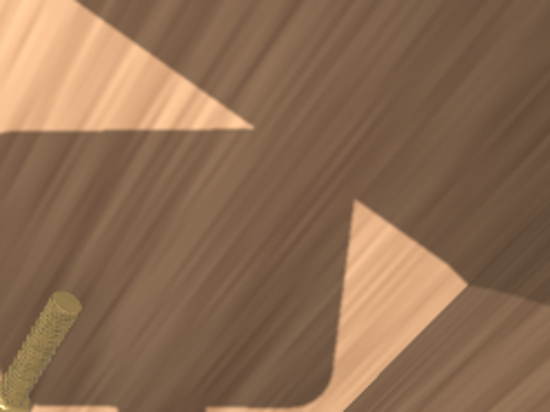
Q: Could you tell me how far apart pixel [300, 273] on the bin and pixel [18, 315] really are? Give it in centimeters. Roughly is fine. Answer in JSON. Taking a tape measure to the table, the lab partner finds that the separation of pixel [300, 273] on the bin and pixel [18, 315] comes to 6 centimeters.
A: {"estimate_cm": 6}
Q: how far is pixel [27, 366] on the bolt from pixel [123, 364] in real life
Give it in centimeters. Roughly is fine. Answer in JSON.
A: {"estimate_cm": 2}
